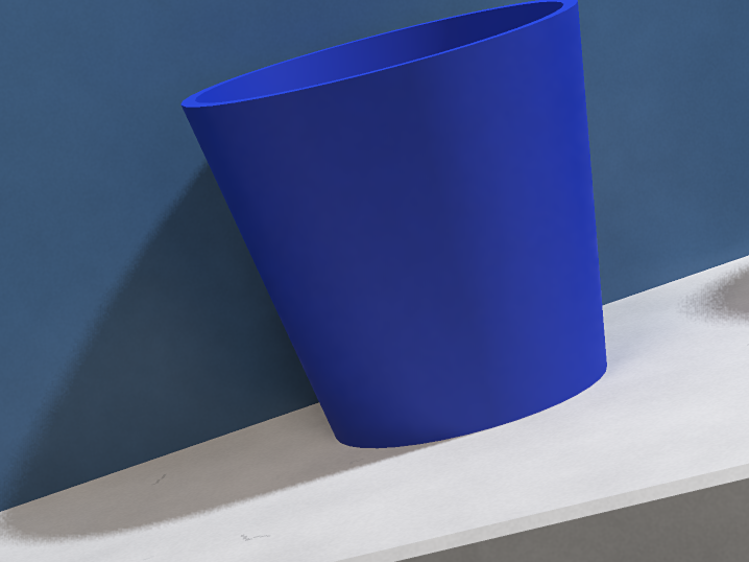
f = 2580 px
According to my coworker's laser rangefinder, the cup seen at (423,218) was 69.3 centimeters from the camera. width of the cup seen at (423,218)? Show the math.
Depth = 69.3 cm (given)
Opposite edges: (261, 276), (592, 190)
Size in pixels = sqrt((592 - 261)^2 + (276 - 190)^2) = 342 px
Physical size = depth * size in pixels / focal length = 69.3 * 342 / 2580 = 9.2 cm
